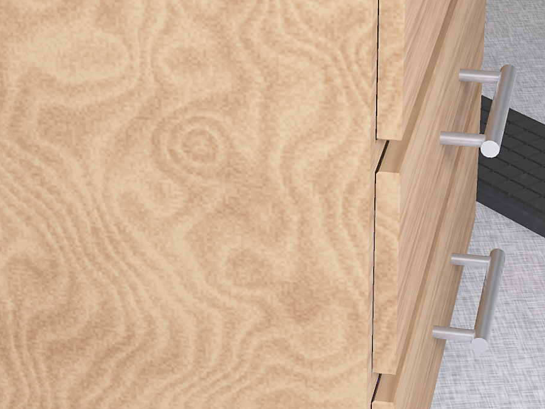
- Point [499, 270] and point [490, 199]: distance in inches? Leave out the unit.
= 9.5
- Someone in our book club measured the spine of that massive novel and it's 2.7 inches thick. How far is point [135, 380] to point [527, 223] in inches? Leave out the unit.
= 20.3
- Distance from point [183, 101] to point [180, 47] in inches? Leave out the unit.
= 1.1
